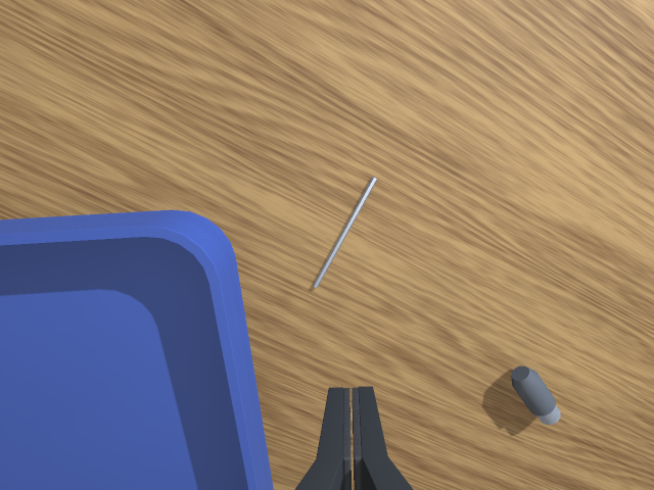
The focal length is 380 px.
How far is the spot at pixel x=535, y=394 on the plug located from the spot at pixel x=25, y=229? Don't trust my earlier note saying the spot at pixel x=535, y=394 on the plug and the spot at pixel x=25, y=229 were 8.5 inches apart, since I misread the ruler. 11.6 inches
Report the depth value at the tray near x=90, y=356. 9.7 inches
